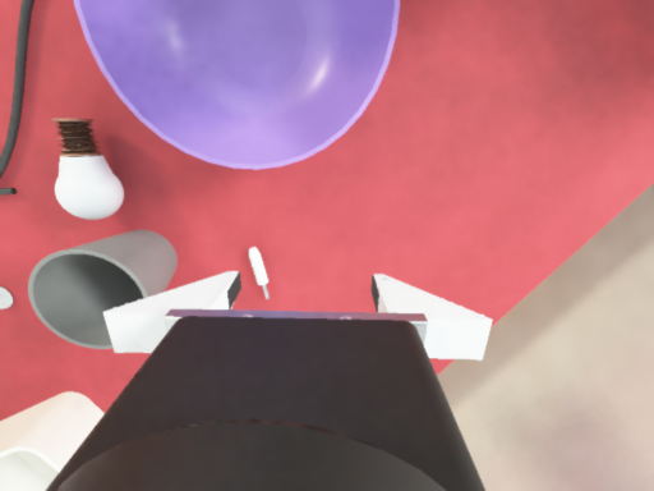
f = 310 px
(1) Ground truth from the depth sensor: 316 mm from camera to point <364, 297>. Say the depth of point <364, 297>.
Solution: 316 mm
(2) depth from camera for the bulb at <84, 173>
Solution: around 227 mm
